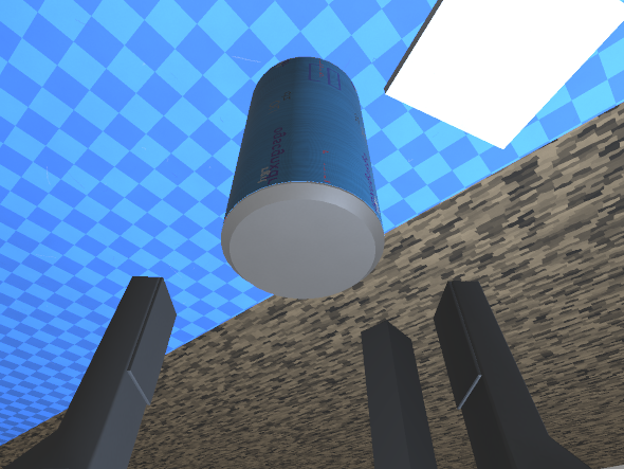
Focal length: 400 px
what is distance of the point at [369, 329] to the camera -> The camera is 1832 millimeters from the point at [369, 329].
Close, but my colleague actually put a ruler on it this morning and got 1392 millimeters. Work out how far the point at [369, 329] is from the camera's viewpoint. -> Using the given value, 1392 millimeters.
